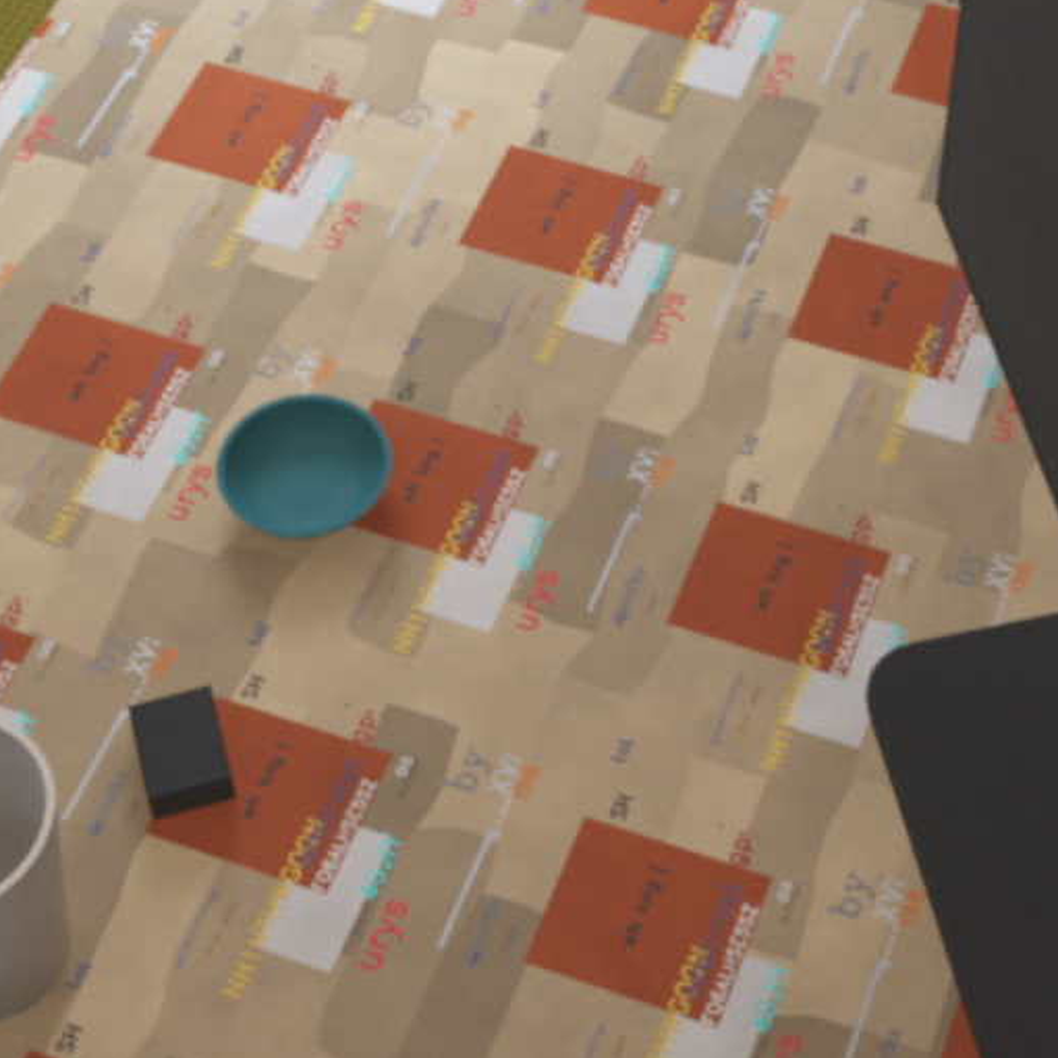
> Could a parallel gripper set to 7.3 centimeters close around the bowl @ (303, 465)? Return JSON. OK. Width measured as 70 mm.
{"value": true}
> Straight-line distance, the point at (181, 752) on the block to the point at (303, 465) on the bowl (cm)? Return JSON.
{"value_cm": 14.3}
